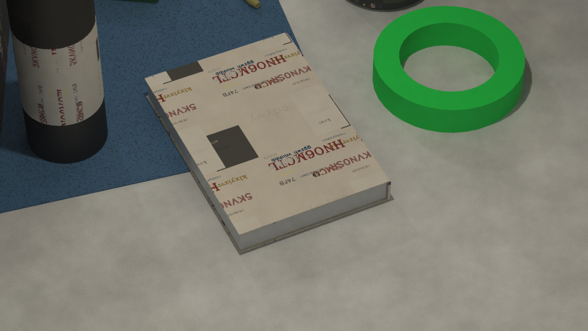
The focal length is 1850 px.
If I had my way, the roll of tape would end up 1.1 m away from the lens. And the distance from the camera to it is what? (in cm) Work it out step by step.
Physical size ≈ 11.4 cm
Edges: (372, 65), (524, 72)
Apparent size = √((524 - 372)² + (72 - 65)²) = 152 px
Depth = focal length × physical size / apparent size = 1850 × 11.4 / 152 = 138.8 cm
